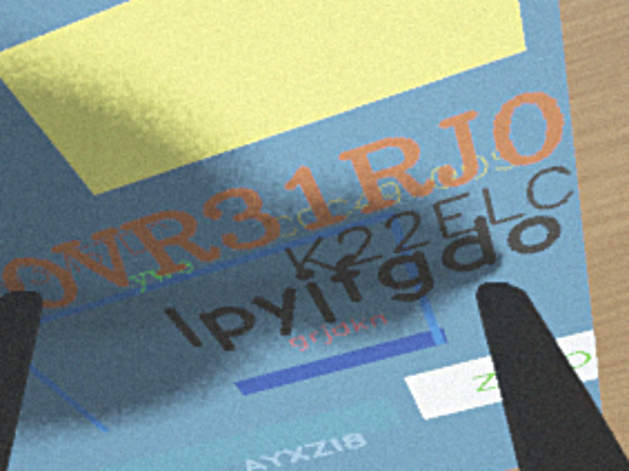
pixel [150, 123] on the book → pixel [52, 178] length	16 mm
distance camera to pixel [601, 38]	104 mm
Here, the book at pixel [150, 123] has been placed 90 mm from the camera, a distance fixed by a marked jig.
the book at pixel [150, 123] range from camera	90 mm
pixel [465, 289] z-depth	122 mm
